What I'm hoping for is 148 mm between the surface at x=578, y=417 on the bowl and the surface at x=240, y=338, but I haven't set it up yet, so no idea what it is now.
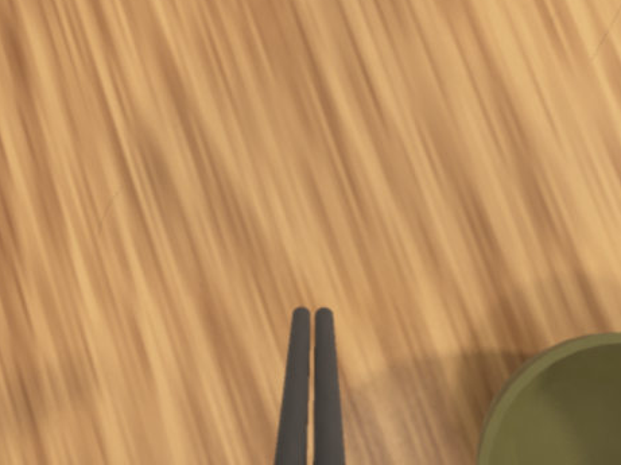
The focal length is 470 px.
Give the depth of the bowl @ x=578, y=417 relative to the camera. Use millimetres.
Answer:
approximately 168 mm
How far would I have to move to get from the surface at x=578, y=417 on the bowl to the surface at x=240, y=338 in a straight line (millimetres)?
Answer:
approximately 127 mm
